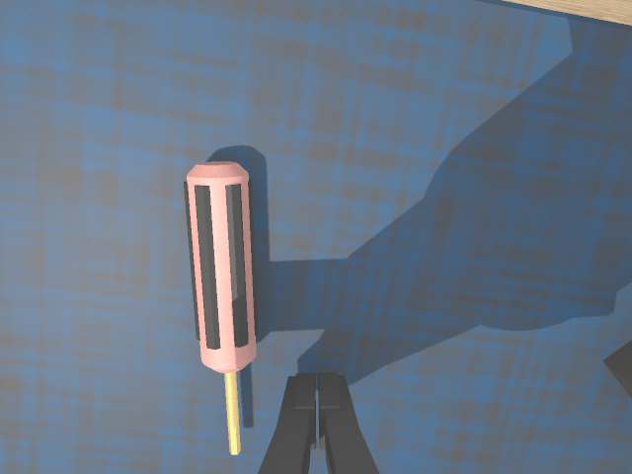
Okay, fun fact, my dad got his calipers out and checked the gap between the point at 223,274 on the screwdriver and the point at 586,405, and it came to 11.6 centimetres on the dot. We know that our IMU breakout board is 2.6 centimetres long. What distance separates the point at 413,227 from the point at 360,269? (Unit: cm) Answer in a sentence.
A string stretched from the point at 413,227 to the point at 360,269 would measure 1.8 centimetres.

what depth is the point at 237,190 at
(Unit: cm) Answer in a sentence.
The distance from the camera to the point at 237,190 is 9.8 centimetres.

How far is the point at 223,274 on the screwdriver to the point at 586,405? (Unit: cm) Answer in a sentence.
The distance from the point at 223,274 on the screwdriver to the point at 586,405 is 11.6 centimetres.

